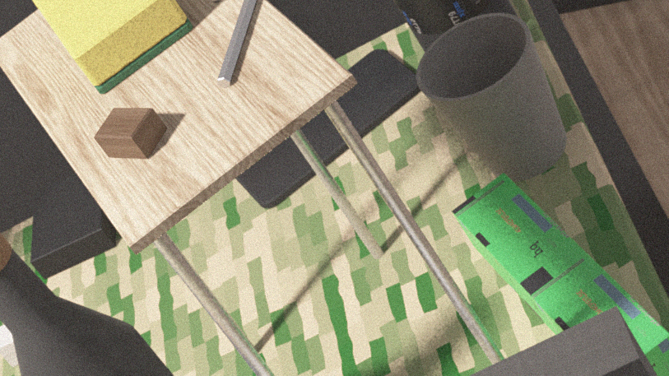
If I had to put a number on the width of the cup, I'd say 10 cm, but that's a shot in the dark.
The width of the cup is 7 cm.
